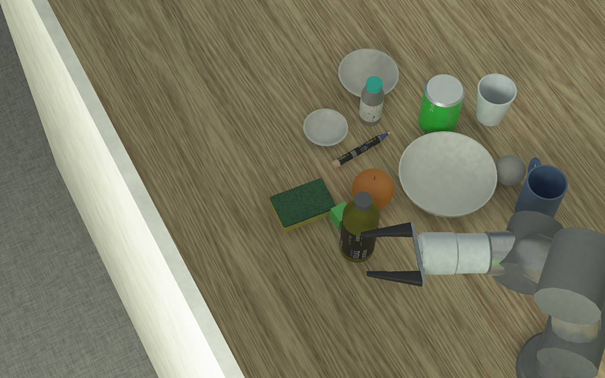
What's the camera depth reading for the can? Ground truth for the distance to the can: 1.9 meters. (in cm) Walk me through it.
Depth = 190.0 cm (your figure)
So the depth is 190.0 cm.
